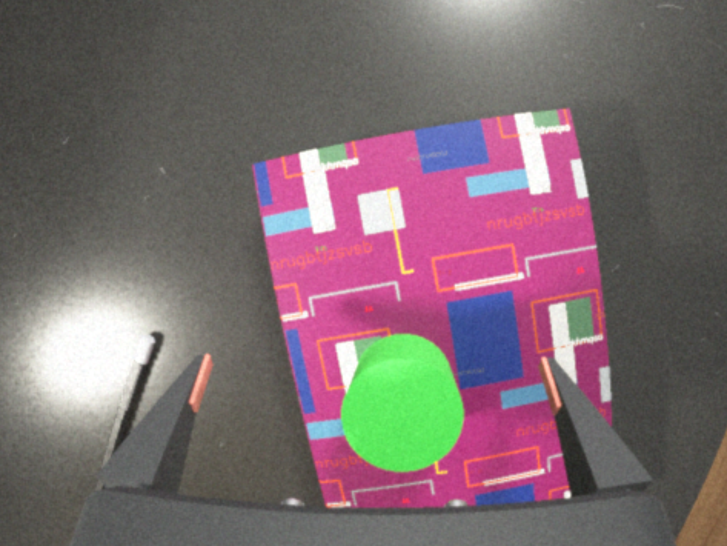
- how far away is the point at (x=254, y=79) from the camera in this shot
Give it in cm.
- Around 20.7 cm.
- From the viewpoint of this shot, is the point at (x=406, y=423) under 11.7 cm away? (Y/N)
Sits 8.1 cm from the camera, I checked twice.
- Y
